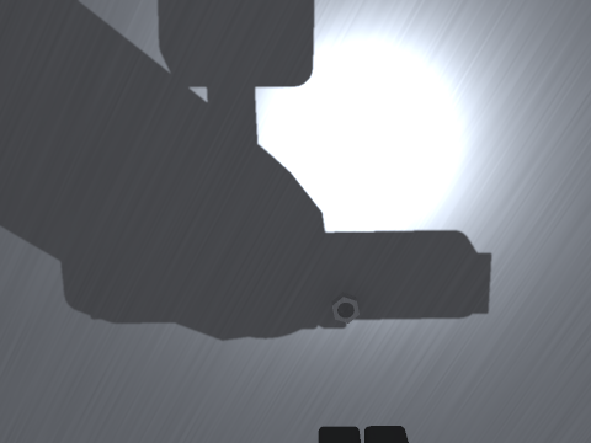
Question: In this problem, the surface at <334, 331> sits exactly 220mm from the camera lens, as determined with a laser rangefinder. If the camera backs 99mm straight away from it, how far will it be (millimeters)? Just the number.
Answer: 319

